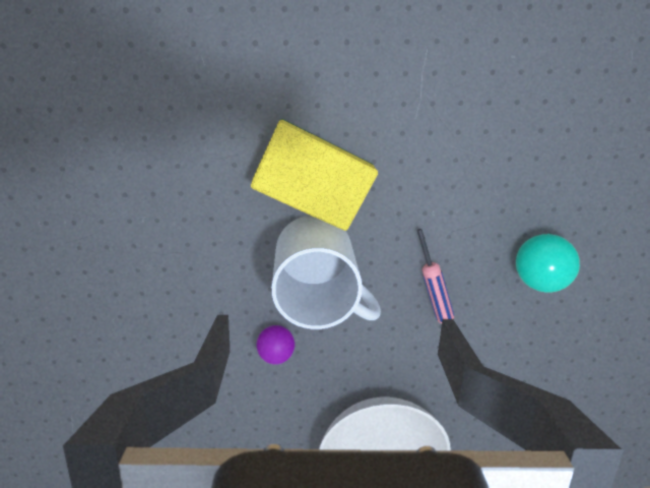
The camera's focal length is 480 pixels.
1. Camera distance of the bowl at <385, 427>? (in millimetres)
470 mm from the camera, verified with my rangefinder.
470 millimeters
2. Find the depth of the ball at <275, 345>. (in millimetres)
397 millimeters
